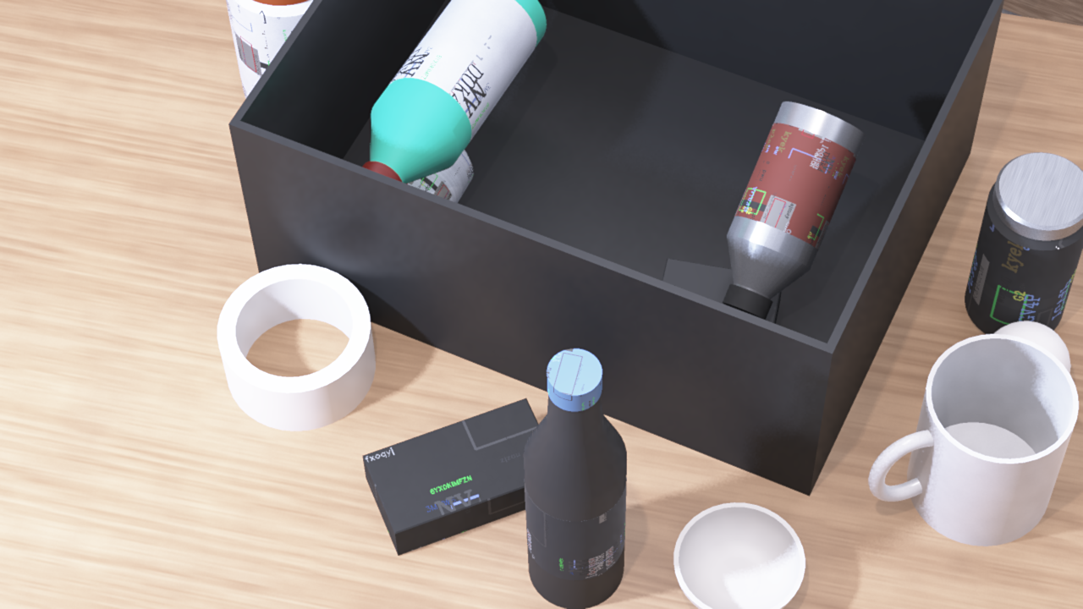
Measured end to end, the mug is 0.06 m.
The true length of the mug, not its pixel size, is 0.06 m.
